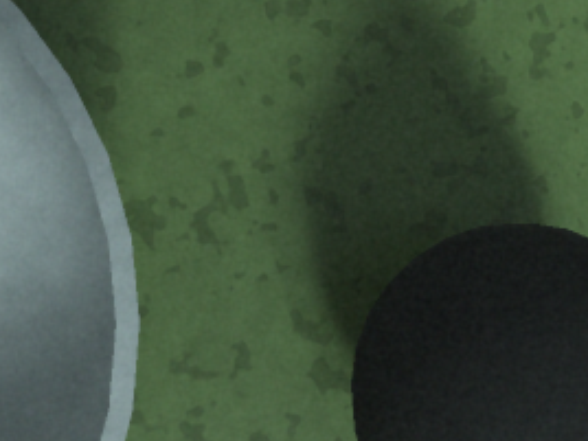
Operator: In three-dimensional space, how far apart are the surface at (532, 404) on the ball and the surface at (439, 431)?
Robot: 1.3 centimeters
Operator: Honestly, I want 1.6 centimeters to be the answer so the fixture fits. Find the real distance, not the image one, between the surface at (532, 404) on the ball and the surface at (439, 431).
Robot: 1.3 centimeters
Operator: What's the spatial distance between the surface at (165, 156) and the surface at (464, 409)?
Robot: 7.4 centimeters
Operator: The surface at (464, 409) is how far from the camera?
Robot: 10.6 centimeters
